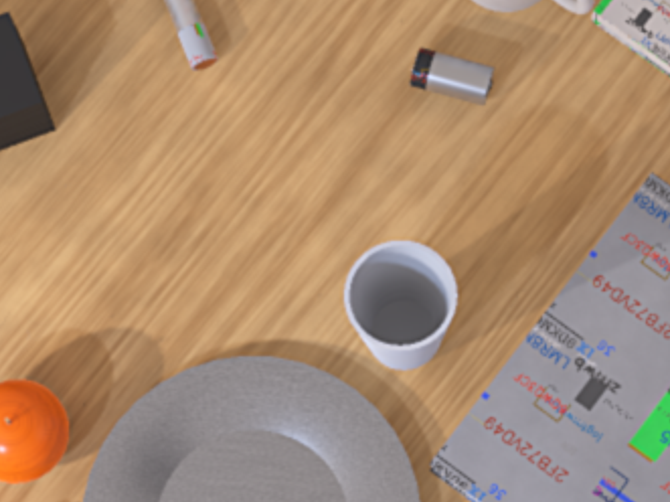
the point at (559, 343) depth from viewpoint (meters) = 1.81
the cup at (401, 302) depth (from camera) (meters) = 1.85
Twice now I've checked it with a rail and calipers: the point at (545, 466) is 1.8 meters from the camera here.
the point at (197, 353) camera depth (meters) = 1.85
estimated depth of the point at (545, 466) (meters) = 1.8
